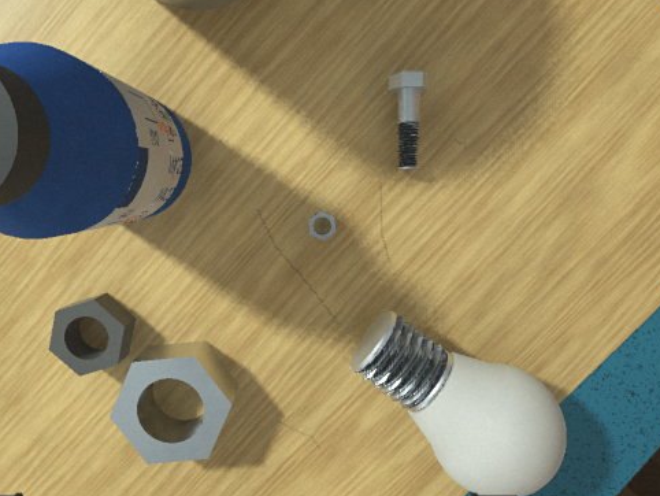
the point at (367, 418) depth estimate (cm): 22
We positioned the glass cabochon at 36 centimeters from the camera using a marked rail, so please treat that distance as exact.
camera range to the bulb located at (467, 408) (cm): 18
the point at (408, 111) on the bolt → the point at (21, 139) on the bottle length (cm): 13
